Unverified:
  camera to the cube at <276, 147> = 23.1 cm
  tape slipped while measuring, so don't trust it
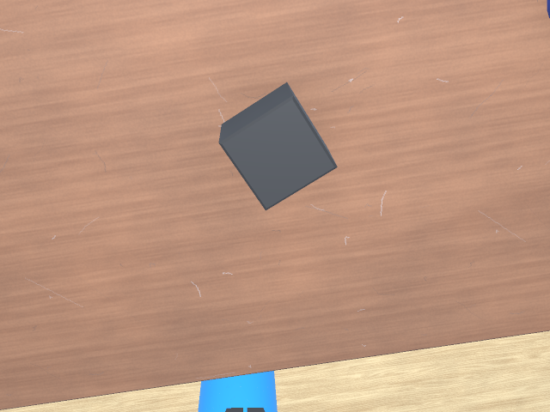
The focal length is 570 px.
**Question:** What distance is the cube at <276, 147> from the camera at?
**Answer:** 19.9 cm

